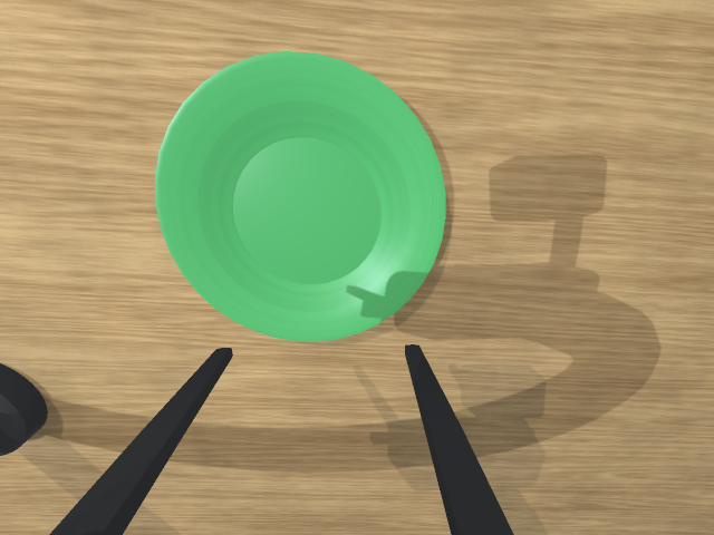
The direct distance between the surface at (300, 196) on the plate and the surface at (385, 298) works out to 8.5 cm.
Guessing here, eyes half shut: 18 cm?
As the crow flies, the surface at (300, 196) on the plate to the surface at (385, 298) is 8.5 cm.
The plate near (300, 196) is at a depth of 17.4 cm.
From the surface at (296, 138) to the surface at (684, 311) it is 31.3 cm.
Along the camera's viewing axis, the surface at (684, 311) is 21.7 cm out.
